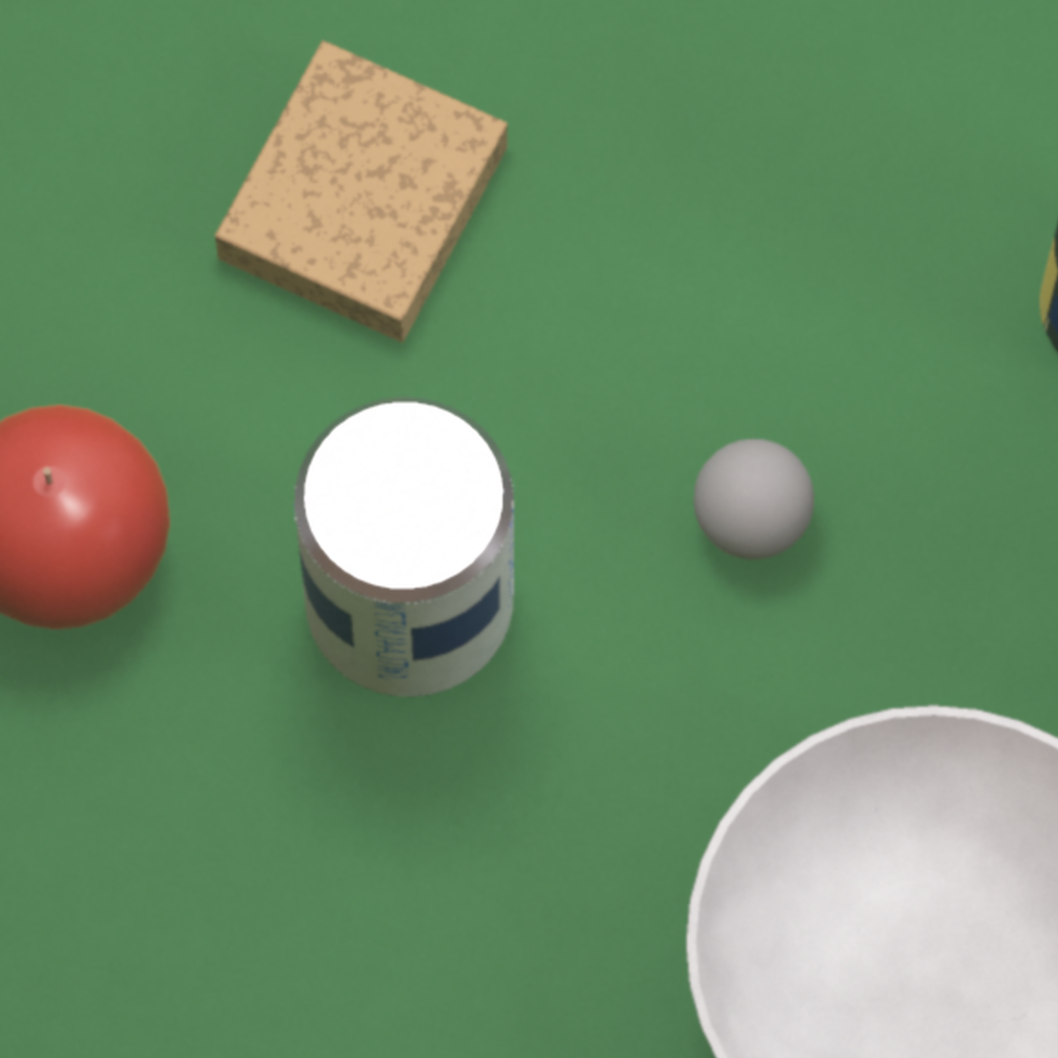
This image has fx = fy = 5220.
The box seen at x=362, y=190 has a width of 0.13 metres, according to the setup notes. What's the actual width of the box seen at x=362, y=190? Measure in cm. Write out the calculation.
Physical span ≈ 13.0 cm (your figure)
So the width is 13.0 cm.
